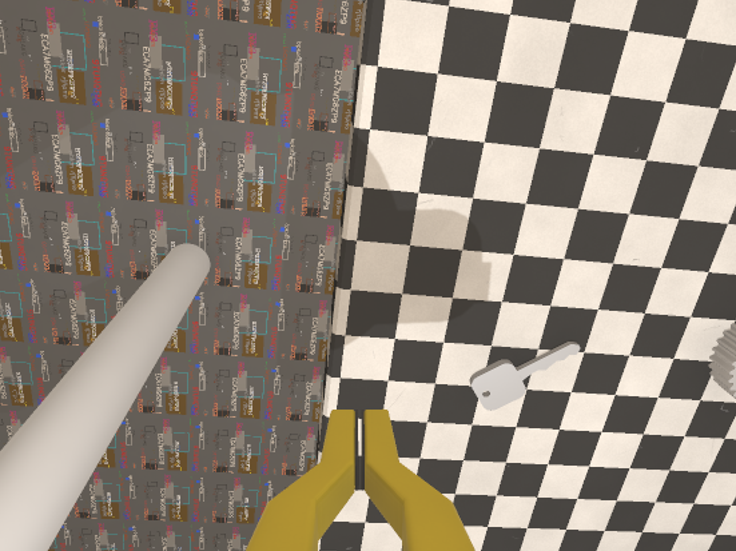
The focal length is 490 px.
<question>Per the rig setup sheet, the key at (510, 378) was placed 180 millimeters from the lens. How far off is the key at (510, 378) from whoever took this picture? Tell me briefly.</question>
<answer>The depth is 180 millimeters.</answer>
